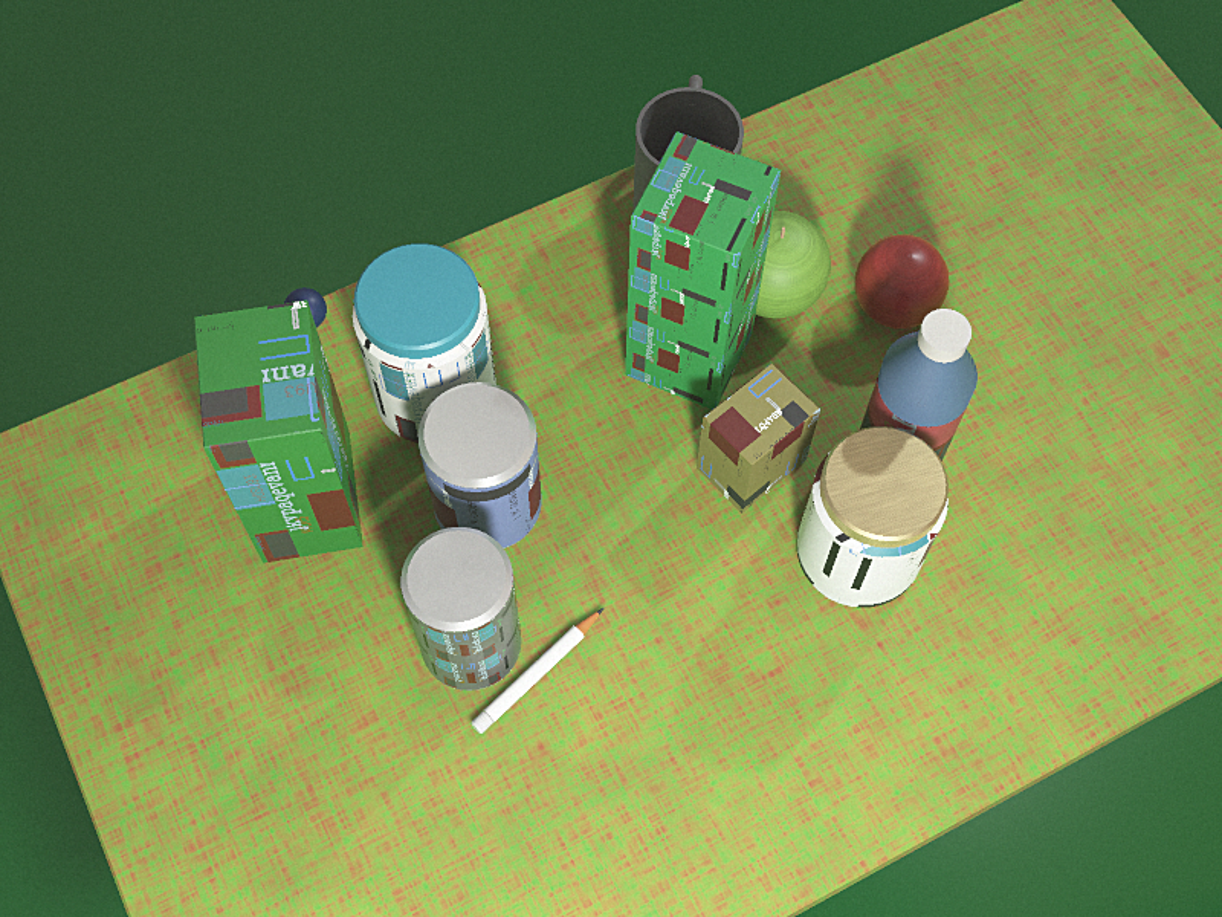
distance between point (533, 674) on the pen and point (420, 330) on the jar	0.232 meters
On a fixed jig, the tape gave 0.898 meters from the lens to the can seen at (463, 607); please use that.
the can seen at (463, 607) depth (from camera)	0.898 meters
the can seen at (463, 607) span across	0.062 meters
